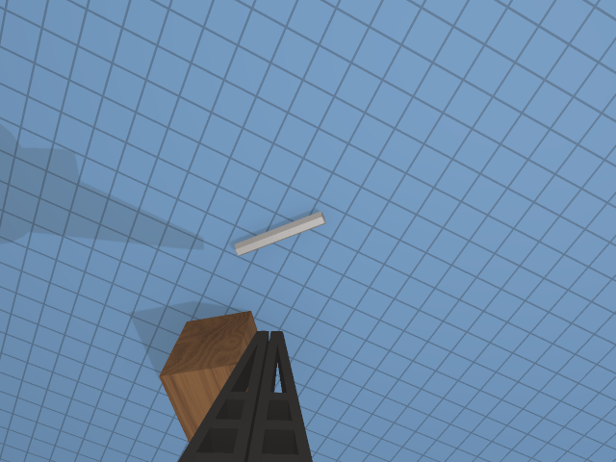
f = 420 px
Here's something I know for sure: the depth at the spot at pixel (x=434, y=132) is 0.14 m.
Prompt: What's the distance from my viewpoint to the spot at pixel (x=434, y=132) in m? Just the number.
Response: 0.14

